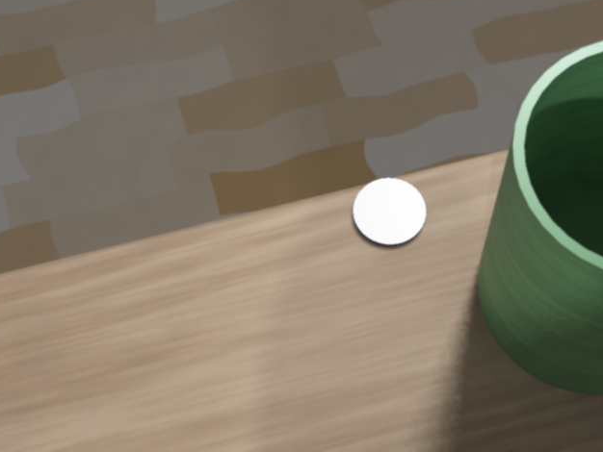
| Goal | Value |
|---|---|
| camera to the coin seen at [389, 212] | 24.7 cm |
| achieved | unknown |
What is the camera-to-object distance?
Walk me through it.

Real size: about 2.4 cm
Edges: (353, 212), (425, 212)
Size in the image = 425 - 353 = 72 px
Focal length: about 1550 px
Depth = focal length * real size / size in the image = 1550 * 2.4 / 72 = 51.7 cm
